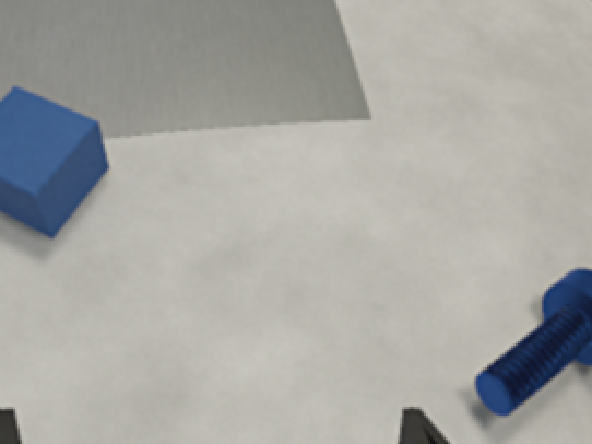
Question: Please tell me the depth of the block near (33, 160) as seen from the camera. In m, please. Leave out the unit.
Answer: 0.247

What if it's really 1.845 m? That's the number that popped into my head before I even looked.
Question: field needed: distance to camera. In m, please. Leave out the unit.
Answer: 0.247

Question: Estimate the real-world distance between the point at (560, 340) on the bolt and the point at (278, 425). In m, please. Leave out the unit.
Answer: 0.11

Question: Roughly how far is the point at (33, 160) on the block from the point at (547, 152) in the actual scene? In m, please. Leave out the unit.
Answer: 0.239

